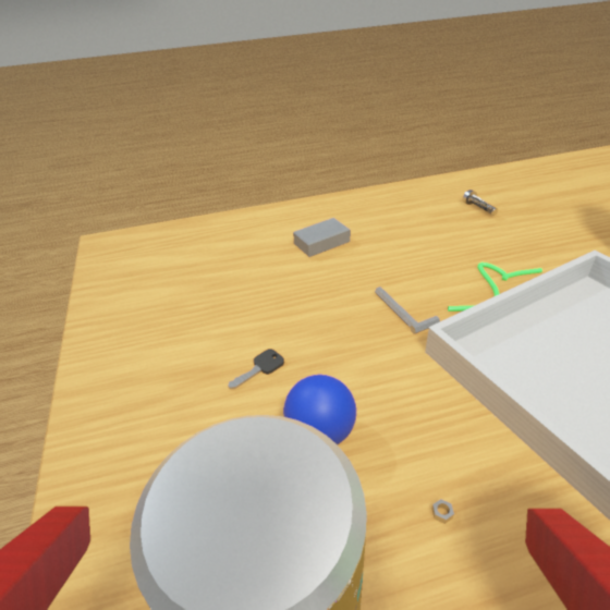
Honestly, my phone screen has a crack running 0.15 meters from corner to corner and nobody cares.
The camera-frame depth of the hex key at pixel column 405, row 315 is 0.365 meters.
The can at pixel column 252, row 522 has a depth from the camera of 0.129 meters.
